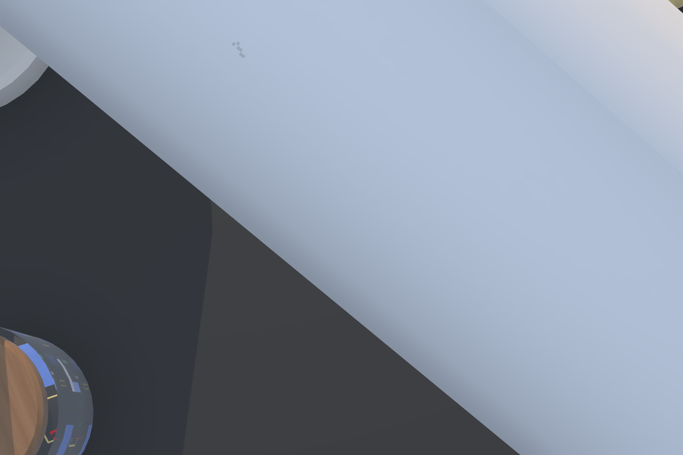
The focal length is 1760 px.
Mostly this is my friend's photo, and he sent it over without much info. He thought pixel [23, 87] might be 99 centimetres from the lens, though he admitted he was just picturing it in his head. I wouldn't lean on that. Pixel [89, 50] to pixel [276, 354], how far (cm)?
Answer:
58.9
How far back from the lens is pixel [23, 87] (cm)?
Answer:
81.3
